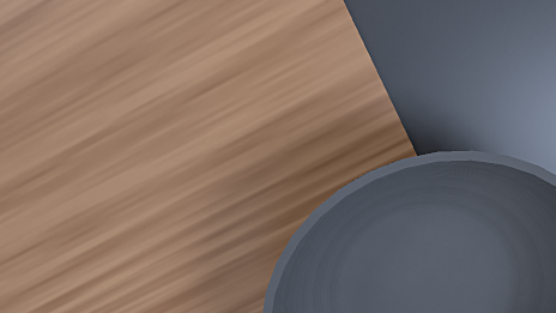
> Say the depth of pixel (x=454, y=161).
15.9 cm
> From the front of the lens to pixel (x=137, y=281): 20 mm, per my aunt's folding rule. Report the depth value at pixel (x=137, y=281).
It looks closer to 19.9 cm, so I'd double-check that 20 mm.
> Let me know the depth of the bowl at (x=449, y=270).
19.4 cm
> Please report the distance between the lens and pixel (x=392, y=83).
18.1 cm
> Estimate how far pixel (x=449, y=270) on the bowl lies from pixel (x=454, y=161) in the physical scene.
5.5 cm
